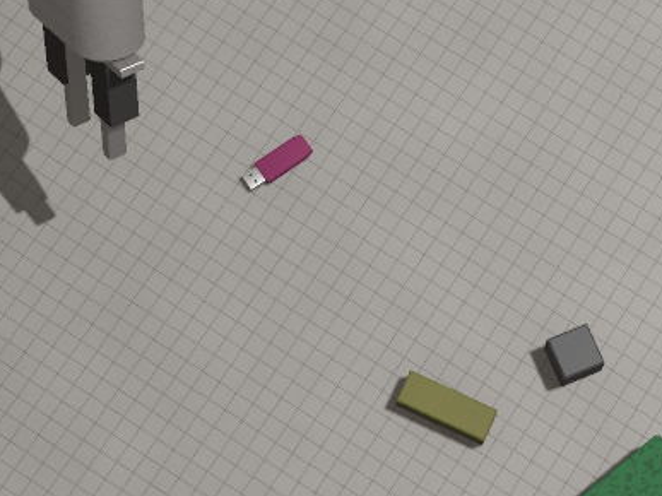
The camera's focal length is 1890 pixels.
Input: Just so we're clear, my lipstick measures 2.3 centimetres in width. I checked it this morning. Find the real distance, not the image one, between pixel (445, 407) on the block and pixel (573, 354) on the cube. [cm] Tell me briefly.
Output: Approximately 8.9 centimetres.
